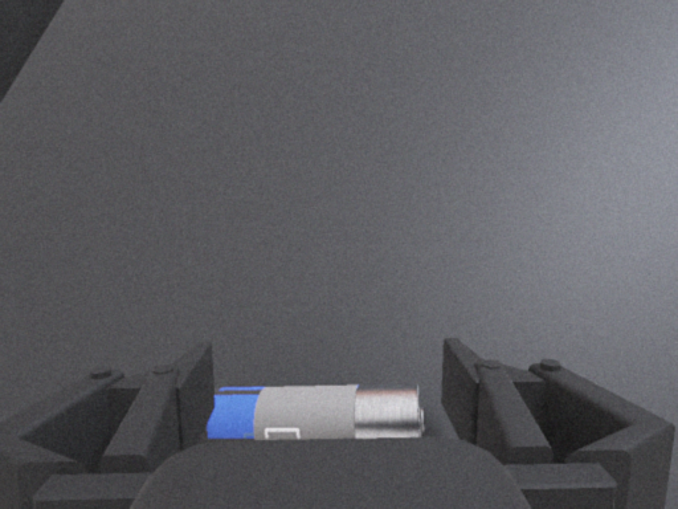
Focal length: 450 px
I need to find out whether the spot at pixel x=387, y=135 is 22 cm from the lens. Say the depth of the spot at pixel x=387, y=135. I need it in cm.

21.7

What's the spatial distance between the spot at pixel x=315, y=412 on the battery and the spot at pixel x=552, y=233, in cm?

11.2

